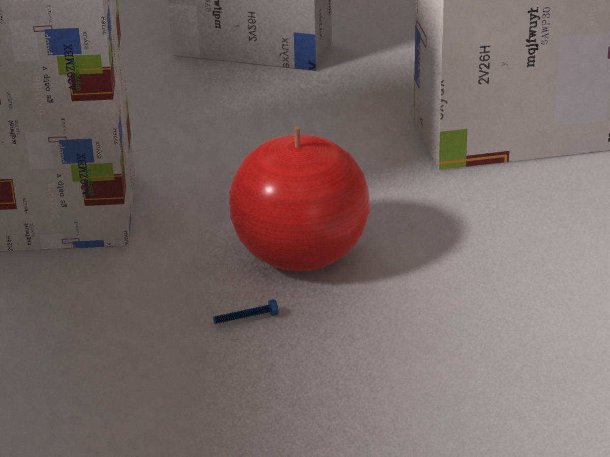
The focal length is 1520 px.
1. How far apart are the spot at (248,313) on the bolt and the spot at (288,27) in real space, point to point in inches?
Somewhere around 10.1 inches.
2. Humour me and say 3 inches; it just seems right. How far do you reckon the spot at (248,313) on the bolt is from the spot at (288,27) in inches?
Just about 10.1 inches.
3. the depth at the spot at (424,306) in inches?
I'd estimate 28.4 inches.
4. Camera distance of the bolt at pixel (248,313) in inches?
28.1 inches or so.
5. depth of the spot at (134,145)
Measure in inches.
Somewhere near 33.6 inches.
